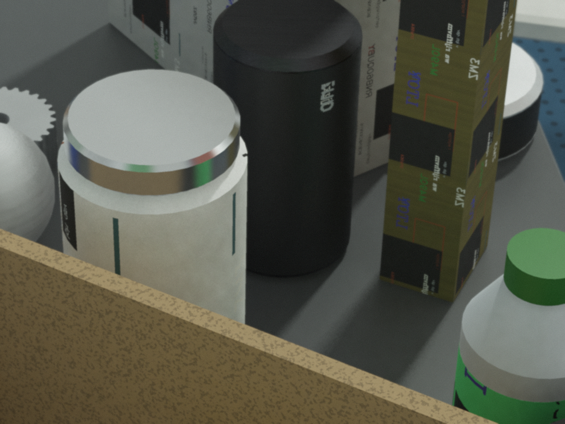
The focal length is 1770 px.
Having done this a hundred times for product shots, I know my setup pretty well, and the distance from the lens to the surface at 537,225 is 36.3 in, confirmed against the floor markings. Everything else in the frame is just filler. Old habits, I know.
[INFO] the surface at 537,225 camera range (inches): 36.3
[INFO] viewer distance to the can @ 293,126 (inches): 32.4
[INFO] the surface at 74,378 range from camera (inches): 28.3
